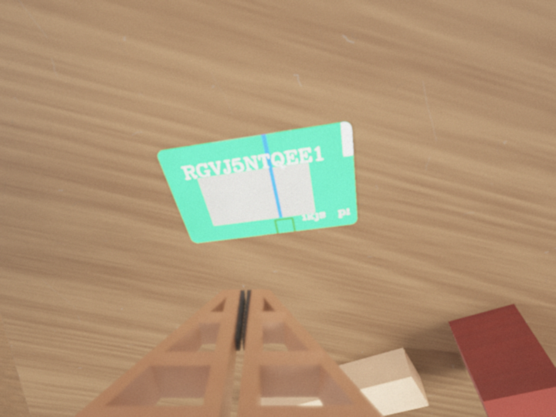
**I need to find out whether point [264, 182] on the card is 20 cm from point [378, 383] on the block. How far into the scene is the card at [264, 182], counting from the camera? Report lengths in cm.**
16.6 cm

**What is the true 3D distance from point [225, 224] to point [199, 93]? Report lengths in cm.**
6.6 cm

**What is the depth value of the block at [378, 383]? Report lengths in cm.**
22.8 cm

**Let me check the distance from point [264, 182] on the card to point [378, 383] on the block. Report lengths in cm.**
15.5 cm

